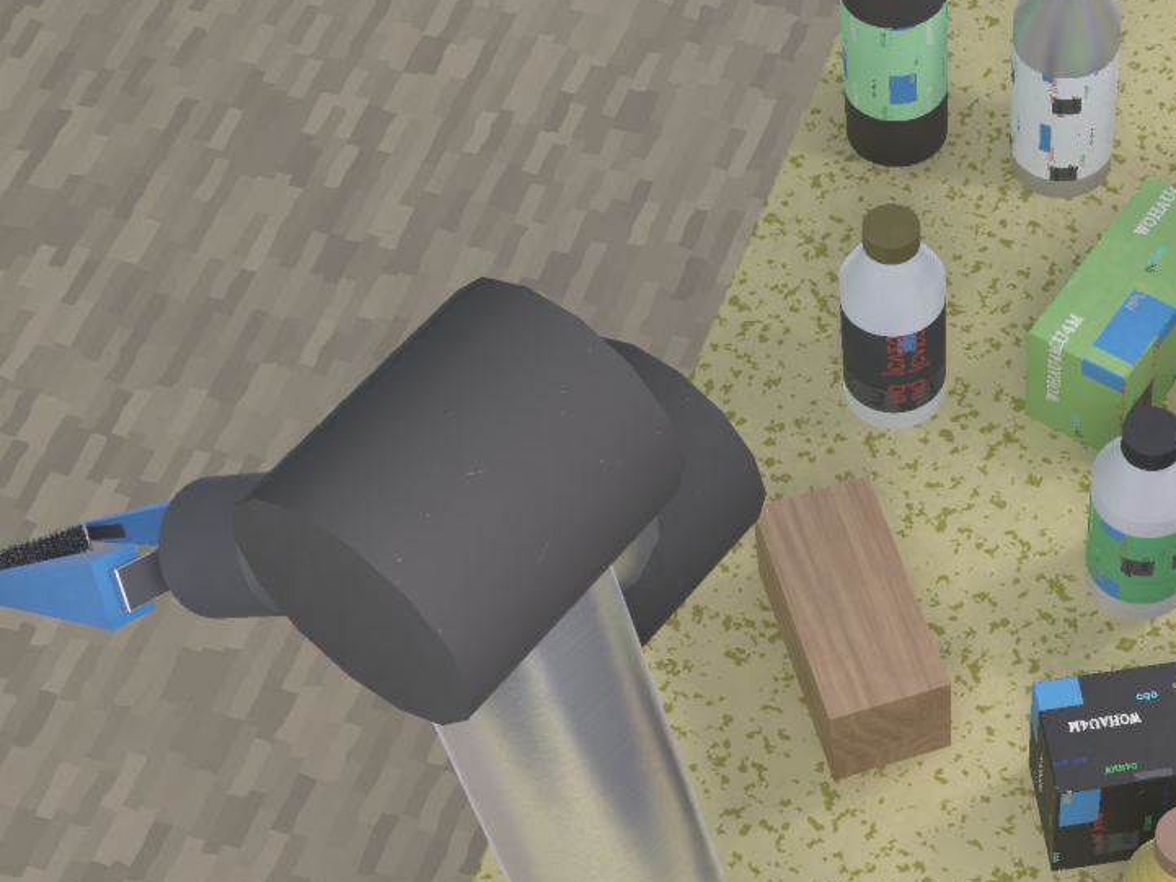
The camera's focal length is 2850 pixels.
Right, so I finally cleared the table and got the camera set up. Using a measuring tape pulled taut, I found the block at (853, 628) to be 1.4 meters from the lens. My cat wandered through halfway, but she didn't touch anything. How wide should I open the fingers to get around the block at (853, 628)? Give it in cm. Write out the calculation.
Depth = 140.0 cm (as stated)
Endpoints: (788, 650), (917, 603)
Apparent span = sqrt((917 - 788)**2 + (650 - 603)**2) = 137 px
Physical span = depth * apparent span / focal length = 140.0 * 137 / 2850 = 6.7 cm
